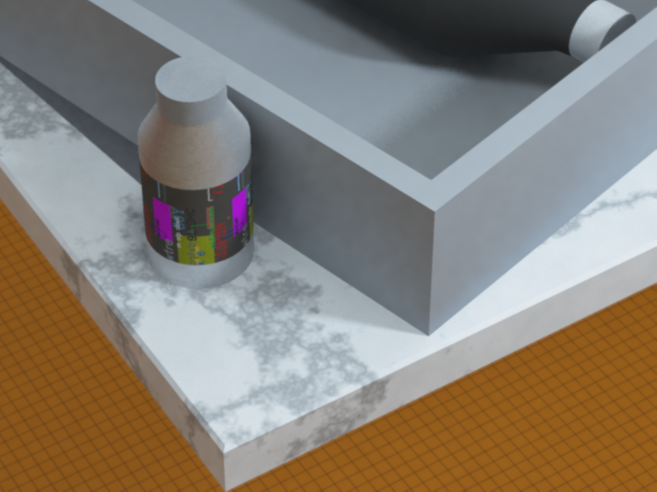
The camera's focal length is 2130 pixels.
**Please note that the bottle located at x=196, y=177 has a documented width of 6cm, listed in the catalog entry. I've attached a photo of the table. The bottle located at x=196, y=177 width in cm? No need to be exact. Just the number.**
6

